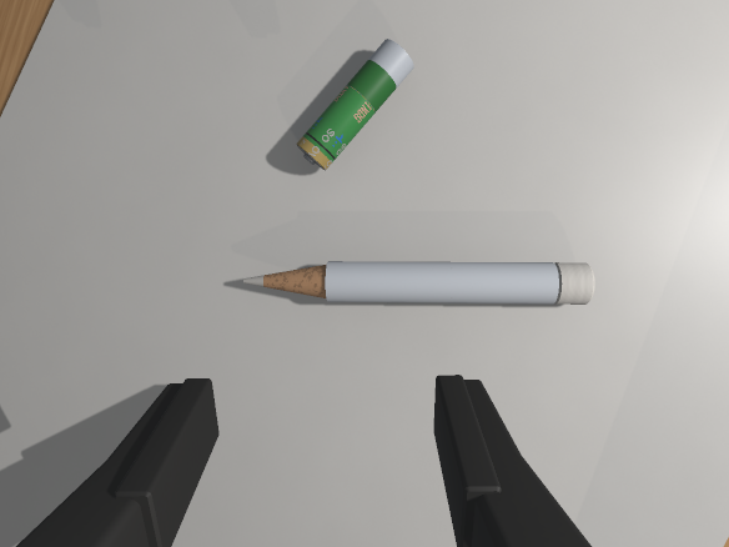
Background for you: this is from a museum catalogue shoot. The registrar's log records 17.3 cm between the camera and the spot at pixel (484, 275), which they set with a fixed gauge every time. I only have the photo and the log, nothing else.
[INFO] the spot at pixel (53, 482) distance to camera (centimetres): 20
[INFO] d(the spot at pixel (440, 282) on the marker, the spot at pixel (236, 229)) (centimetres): 8.1
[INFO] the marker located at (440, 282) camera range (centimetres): 17.3
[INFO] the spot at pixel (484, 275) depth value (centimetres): 17.3
